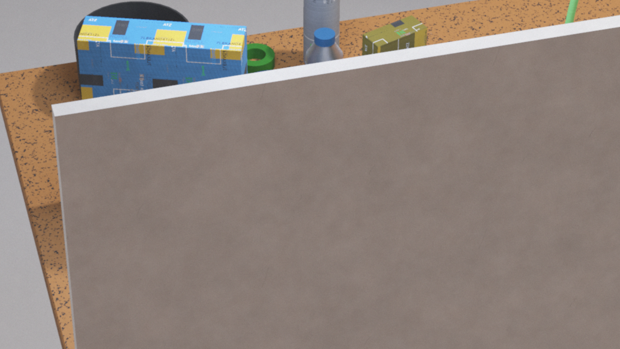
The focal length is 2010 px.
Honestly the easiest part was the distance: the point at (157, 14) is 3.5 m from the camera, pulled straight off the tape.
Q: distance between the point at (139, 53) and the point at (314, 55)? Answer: about 0.5 m
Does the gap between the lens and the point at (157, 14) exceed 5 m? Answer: no
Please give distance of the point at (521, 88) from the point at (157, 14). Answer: about 1.1 m
